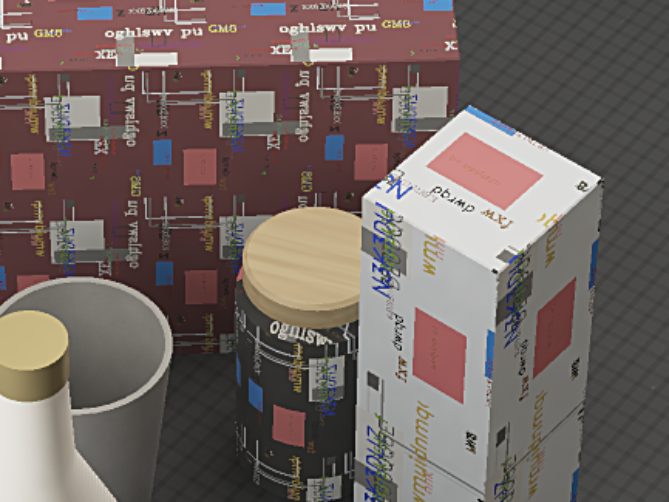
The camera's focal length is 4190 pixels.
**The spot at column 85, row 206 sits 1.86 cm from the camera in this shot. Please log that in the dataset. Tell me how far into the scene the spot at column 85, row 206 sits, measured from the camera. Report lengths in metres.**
I think there's been a mix-up: it looks like 1.86 m, not 1.86 cm.

